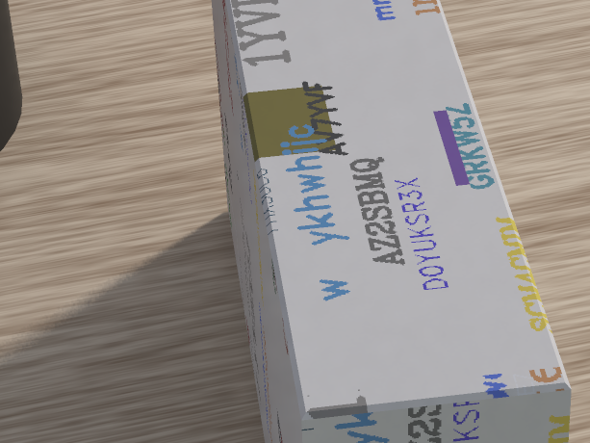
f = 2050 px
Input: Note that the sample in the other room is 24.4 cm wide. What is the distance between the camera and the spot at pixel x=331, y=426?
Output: 29.6 cm.
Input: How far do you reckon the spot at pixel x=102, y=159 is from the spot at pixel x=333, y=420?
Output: 22.2 cm.
